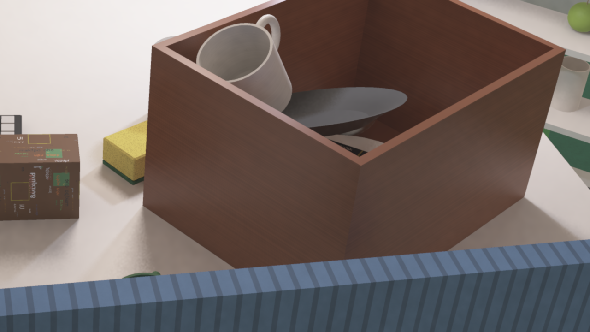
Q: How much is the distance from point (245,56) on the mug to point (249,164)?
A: 156 millimeters.
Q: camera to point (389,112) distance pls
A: 1599 millimeters.
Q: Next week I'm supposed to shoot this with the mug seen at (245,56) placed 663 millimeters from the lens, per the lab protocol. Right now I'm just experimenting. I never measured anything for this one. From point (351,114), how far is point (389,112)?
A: 246 millimeters.
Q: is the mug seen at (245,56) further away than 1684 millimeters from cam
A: No.
